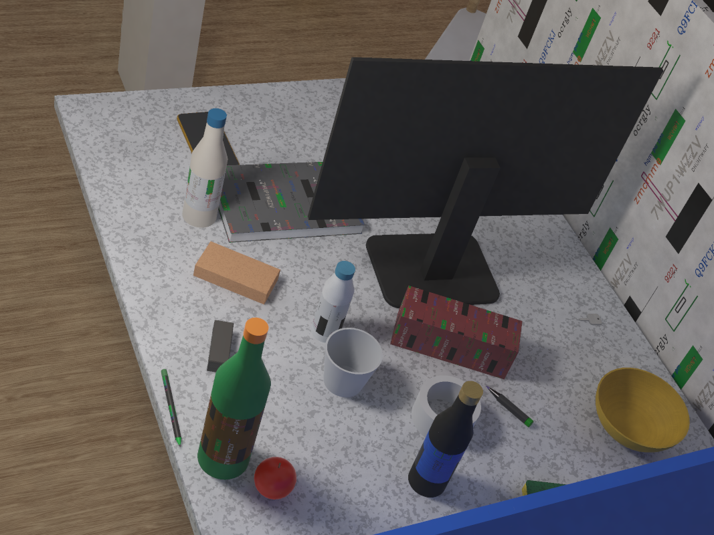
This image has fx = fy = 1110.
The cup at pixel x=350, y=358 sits 1.78 m from the camera.
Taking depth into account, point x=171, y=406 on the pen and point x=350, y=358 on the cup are 0.3 m apart.
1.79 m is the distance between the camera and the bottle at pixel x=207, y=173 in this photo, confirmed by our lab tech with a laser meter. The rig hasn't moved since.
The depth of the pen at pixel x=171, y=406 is 1.61 m.
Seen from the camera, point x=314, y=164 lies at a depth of 2.02 m.
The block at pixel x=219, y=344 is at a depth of 1.68 m.
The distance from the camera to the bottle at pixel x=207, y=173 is 1.79 m.
